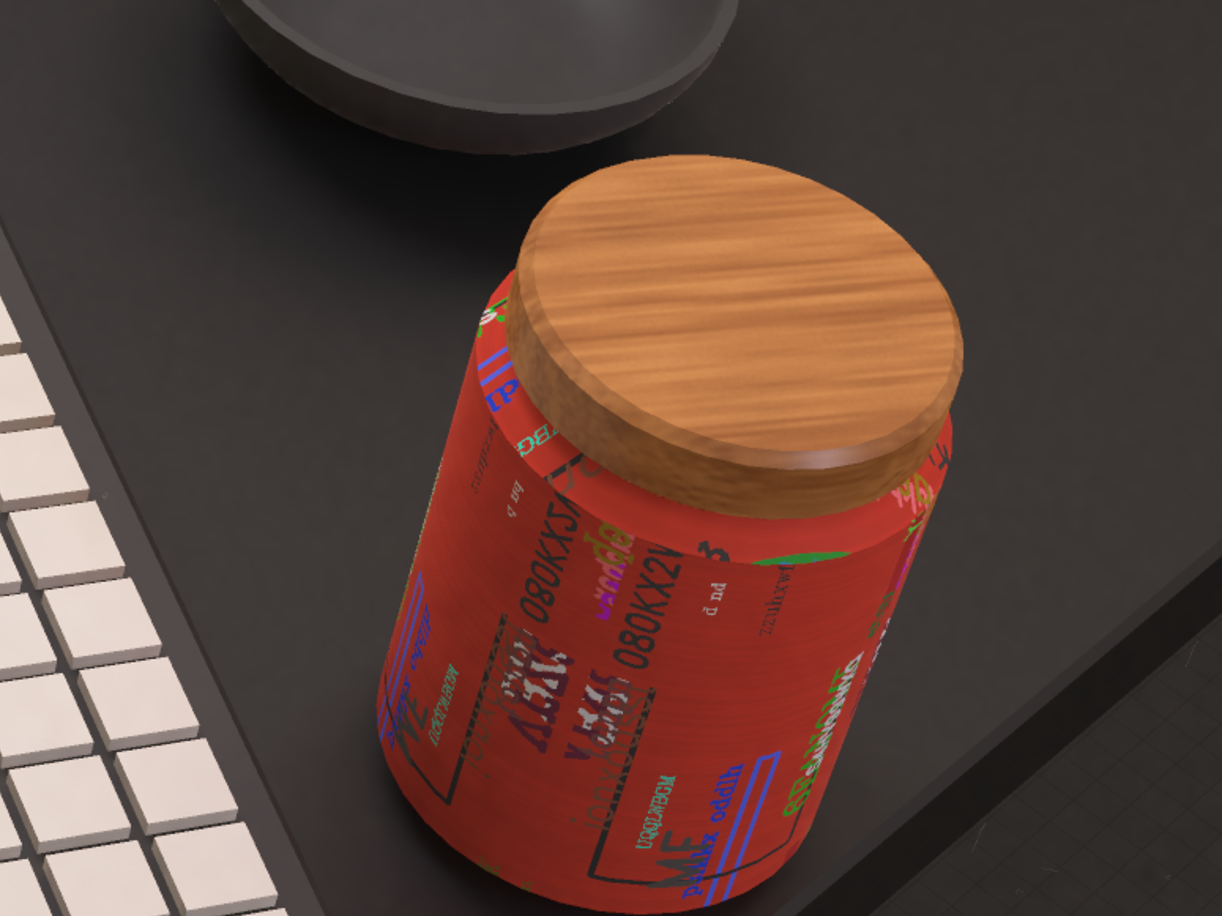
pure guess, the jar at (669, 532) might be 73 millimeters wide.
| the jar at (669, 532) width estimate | 78 millimeters |
